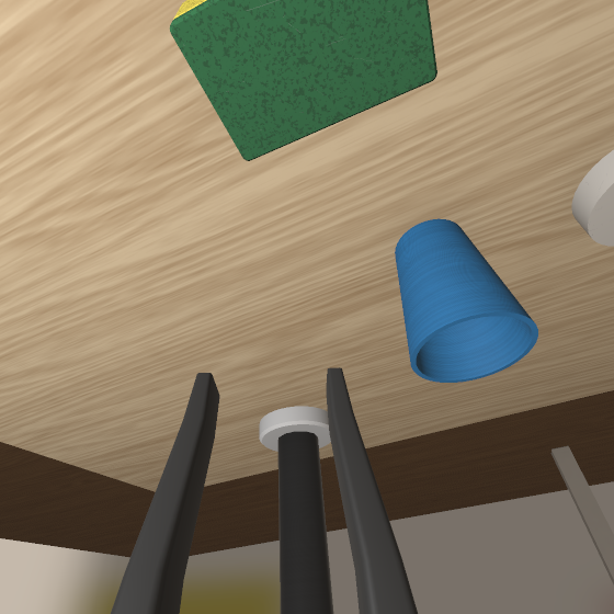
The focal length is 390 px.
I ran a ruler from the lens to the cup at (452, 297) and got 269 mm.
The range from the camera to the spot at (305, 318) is 429 mm.
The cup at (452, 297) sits 269 mm from the camera.
